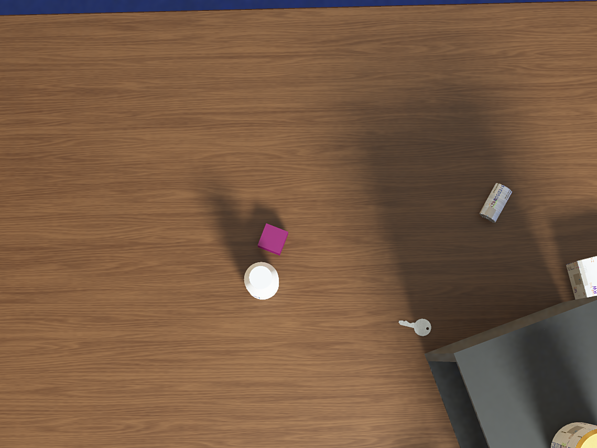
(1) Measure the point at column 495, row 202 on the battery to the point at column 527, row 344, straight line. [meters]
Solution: 0.35
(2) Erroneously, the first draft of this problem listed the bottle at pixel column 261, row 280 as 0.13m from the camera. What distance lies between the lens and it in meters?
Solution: 1.61
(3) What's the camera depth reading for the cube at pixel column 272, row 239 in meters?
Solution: 1.71
